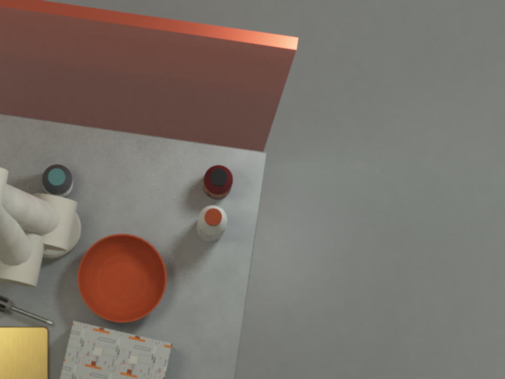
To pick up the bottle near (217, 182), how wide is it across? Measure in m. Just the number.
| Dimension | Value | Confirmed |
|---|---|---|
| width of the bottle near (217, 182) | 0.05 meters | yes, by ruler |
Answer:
0.05
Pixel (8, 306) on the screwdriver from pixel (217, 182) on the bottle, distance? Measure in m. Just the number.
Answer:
0.42
